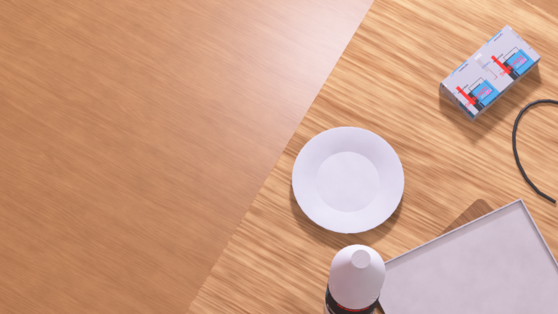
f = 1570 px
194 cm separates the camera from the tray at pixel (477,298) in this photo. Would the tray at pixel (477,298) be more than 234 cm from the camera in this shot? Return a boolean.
false
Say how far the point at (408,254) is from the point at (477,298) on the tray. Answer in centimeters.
10 cm
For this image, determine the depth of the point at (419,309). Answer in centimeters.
193 cm
